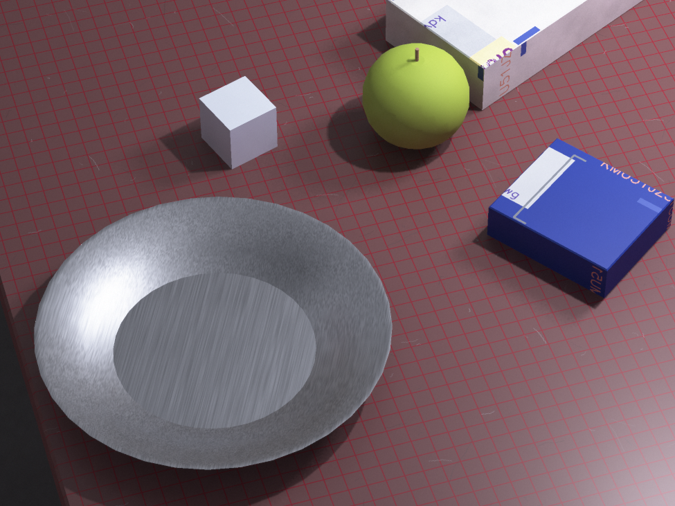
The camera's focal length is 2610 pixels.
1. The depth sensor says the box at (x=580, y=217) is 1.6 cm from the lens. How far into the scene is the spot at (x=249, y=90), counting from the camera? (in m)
1.72 m.
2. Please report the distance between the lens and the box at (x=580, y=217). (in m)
About 1.65 m, going by the photo. Is 1.6 cm a typo?
